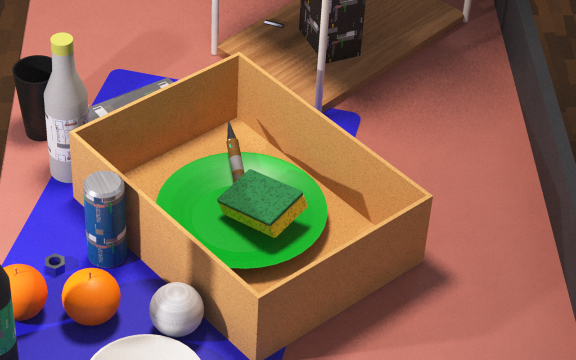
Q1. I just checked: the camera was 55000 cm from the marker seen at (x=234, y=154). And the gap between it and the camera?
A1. That 55000 cm doesn't fit this picture. I'd estimate 207 cm.

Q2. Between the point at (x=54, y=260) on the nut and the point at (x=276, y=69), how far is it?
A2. 52 cm.

